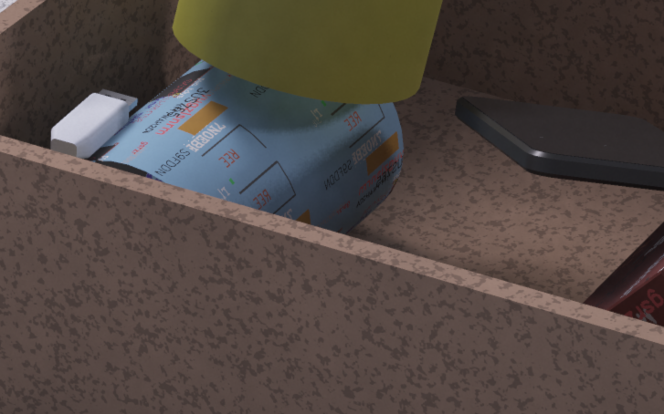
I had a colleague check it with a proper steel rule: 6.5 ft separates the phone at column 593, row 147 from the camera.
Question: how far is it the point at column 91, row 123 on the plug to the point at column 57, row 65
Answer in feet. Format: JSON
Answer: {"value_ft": 0.2}

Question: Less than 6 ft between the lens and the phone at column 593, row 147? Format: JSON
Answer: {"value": false}

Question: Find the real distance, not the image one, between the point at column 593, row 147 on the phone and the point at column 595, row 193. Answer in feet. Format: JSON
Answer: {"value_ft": 0.9}

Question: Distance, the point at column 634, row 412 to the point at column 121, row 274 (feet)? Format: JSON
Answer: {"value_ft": 0.9}

